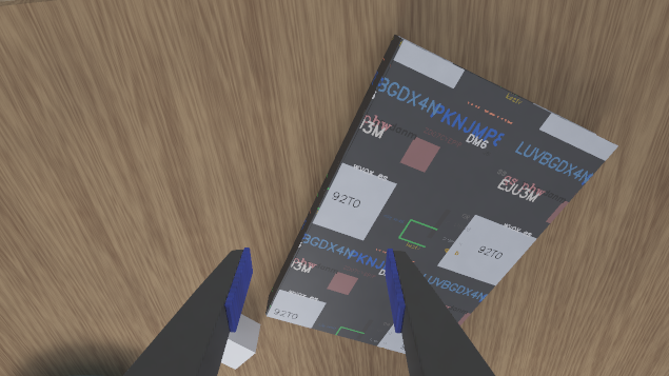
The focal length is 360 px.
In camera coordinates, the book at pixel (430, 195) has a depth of 22 cm.
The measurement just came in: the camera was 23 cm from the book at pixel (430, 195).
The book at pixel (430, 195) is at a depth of 23 cm.
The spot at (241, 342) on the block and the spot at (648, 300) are 35 cm apart.
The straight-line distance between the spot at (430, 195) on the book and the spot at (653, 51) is 15 cm.
